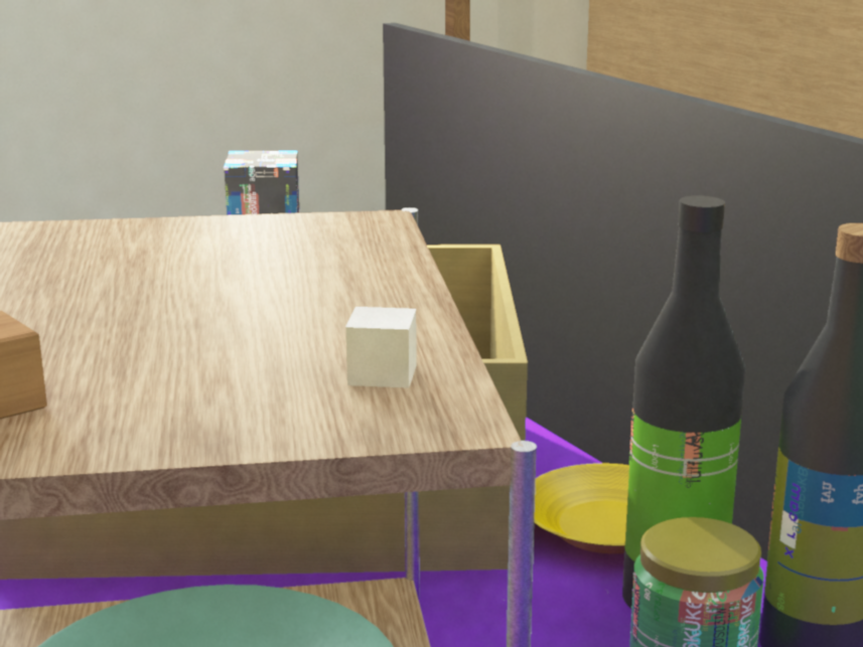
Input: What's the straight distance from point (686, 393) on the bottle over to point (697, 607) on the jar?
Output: 5.8 inches
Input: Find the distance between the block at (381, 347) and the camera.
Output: 24.5 inches
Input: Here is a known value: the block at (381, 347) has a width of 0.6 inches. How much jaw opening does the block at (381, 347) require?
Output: 0.6 inches
